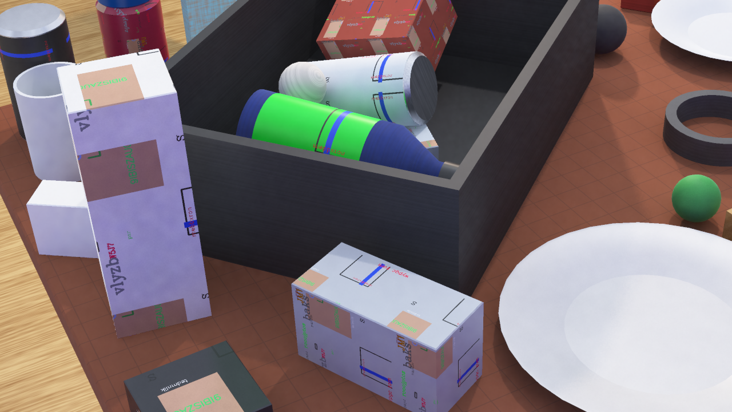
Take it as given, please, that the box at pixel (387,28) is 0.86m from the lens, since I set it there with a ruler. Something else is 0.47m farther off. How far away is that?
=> 1.33m
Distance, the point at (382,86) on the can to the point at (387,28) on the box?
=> 0.069m
